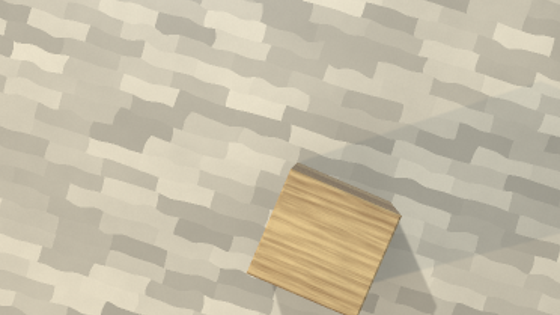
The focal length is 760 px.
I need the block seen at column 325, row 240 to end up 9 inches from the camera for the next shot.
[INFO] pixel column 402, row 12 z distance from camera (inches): 14
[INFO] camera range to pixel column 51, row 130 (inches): 15
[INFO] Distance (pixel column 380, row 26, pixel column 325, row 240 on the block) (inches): 5
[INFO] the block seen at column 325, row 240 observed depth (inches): 12
